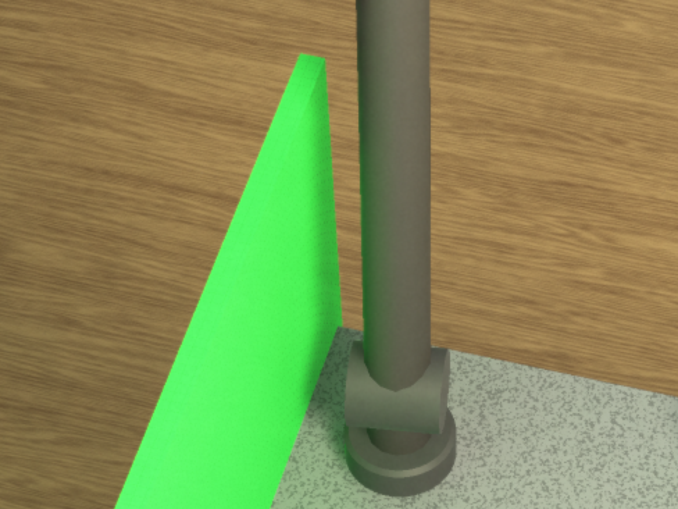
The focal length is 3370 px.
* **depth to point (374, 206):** 2.5 m
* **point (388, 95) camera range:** 2.4 m
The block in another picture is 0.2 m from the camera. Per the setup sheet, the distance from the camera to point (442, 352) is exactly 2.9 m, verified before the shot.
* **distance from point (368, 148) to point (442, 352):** 0.3 m
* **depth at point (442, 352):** 2.9 m
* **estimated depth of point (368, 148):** 2.7 m
